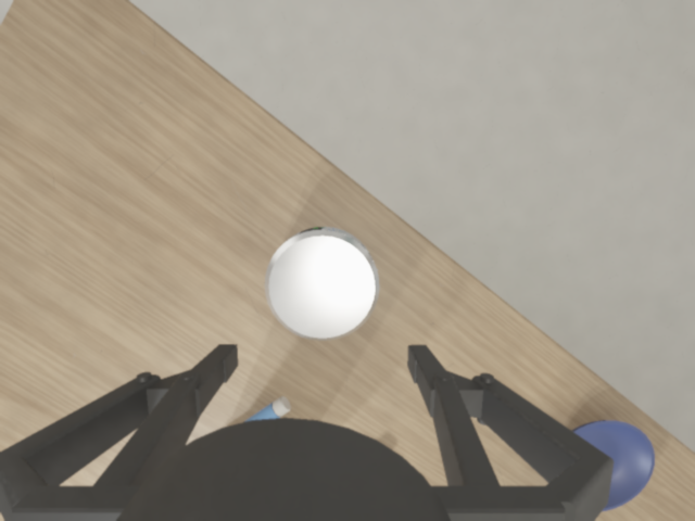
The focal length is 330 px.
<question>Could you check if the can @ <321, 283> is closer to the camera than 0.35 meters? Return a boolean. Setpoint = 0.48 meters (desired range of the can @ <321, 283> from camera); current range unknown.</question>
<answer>True</answer>
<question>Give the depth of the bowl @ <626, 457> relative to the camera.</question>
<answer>0.31 meters</answer>
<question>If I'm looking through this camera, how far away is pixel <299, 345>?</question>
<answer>0.29 meters</answer>
